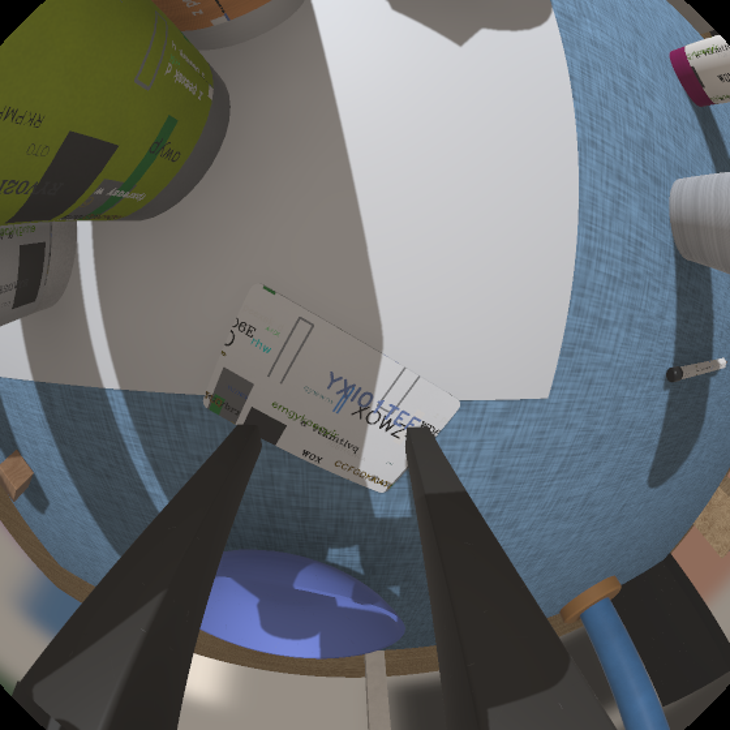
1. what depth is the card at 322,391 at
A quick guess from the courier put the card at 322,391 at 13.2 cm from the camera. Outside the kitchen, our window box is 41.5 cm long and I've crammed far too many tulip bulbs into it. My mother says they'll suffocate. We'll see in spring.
10.5 cm
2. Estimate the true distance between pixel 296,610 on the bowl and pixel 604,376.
24.4 cm
